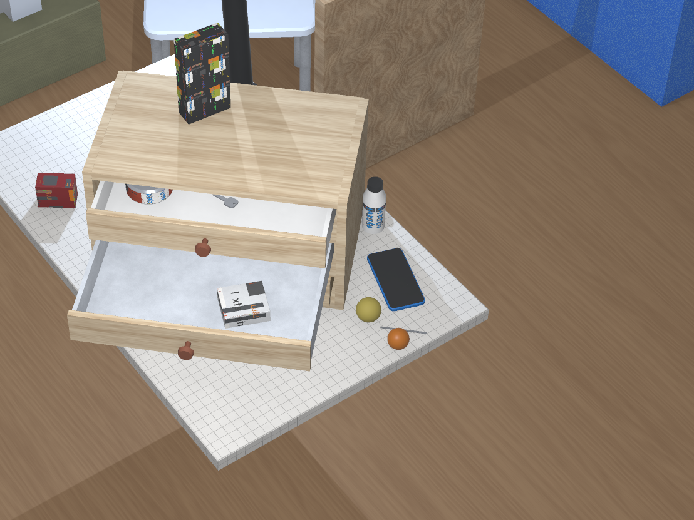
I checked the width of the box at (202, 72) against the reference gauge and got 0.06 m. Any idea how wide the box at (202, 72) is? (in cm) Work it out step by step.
Actual size ≈ 6.0 cm (from the question)
No estimate is needed, so the answer is 6.0 cm.
